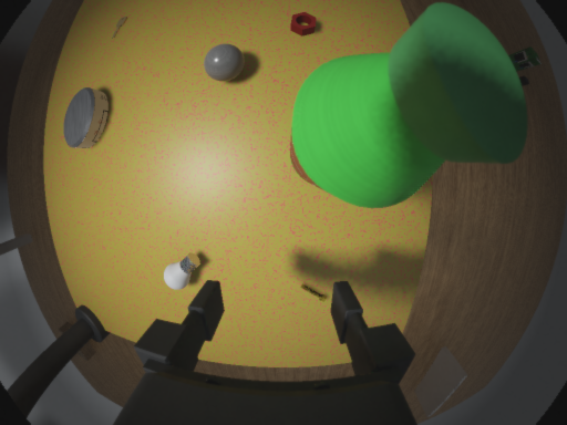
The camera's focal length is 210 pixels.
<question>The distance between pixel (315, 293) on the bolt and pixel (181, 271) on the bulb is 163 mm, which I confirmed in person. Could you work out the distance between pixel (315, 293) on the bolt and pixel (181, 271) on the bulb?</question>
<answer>163 mm</answer>
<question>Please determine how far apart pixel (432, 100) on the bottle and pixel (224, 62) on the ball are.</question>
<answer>201 mm</answer>
